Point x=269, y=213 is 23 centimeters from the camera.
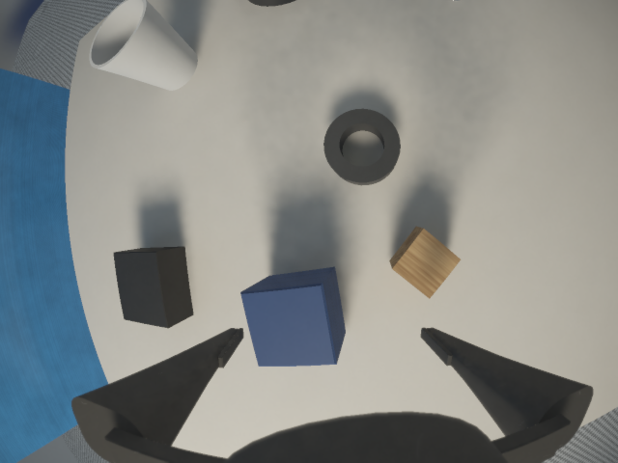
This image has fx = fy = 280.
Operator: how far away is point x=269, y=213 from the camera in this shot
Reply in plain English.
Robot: The camera is 23 centimeters from point x=269, y=213.
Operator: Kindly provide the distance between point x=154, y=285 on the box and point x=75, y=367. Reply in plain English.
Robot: It comes to 43.3 centimeters.
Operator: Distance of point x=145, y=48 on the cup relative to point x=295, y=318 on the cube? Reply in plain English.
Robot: It comes to 23.8 centimeters.
